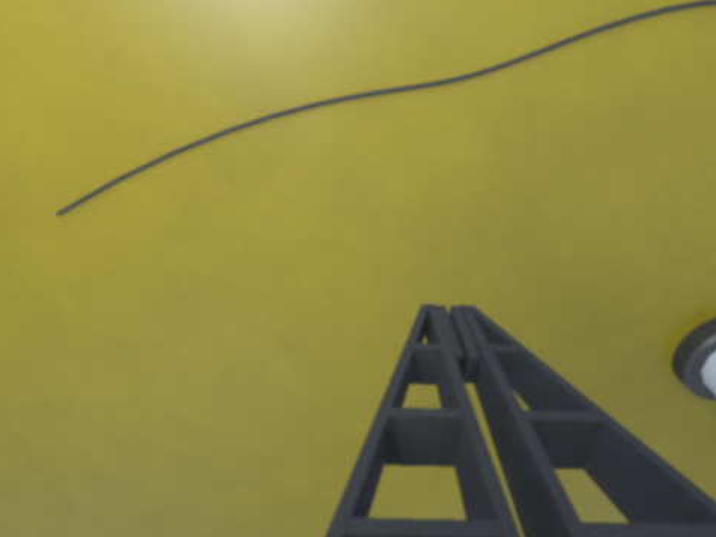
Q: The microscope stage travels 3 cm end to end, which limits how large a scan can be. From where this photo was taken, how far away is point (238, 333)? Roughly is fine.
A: 40 cm
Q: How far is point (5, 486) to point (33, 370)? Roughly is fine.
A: 21 cm
